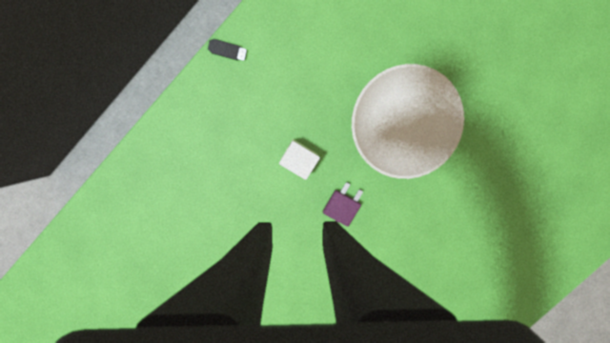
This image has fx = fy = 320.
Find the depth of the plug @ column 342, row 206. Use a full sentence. The depth at the plug @ column 342, row 206 is 46.7 cm.
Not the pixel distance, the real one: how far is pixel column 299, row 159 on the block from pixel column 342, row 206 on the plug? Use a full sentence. The Euclidean distance from pixel column 299, row 159 on the block to pixel column 342, row 206 on the plug measures 9.8 cm.
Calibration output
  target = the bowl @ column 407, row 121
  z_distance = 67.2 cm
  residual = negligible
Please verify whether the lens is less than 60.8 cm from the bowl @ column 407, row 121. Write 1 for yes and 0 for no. 0
